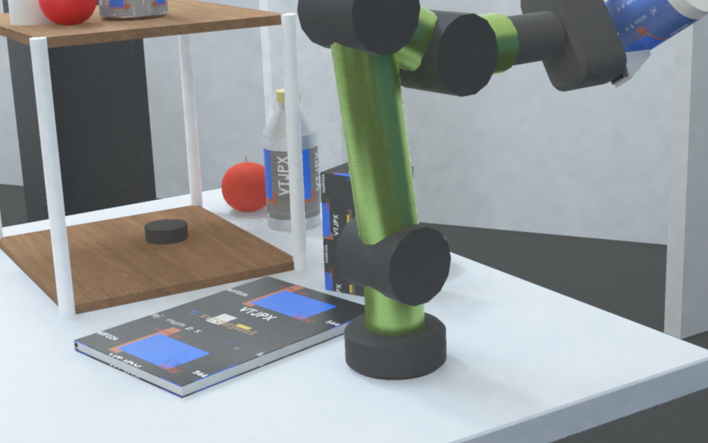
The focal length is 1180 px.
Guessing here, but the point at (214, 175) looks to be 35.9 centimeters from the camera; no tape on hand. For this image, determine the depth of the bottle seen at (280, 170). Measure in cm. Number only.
145.3

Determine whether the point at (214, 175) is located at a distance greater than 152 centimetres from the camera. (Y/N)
Y

